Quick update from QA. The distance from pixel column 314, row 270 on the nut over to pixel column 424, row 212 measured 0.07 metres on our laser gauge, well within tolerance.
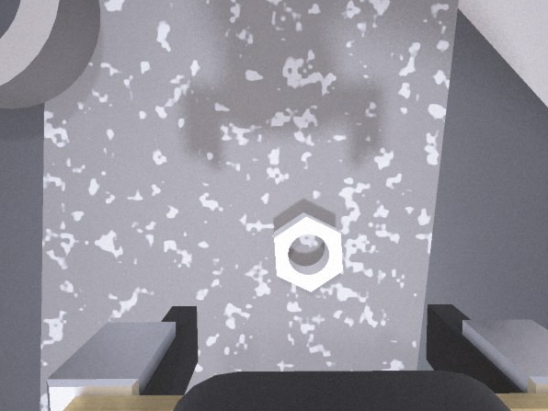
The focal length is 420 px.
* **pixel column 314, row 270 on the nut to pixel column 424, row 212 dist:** 0.07 metres.
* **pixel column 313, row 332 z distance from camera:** 0.24 metres.
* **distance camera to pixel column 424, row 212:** 0.23 metres.
